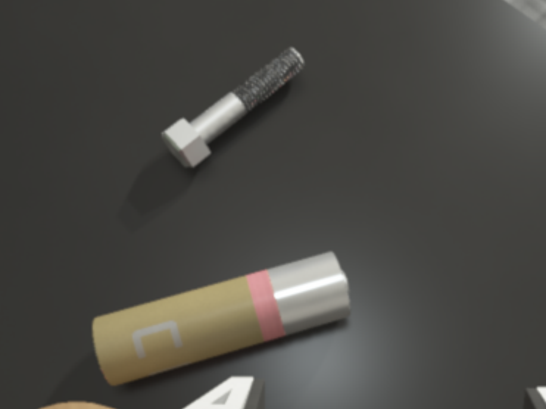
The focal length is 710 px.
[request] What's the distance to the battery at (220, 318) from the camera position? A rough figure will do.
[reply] I'd estimate 18 centimeters.
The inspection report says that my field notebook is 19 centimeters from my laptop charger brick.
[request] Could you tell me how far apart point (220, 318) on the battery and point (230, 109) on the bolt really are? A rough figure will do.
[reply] Straight line: 6 centimeters.
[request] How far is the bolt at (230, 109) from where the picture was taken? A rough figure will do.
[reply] About 21 centimeters from the camera.
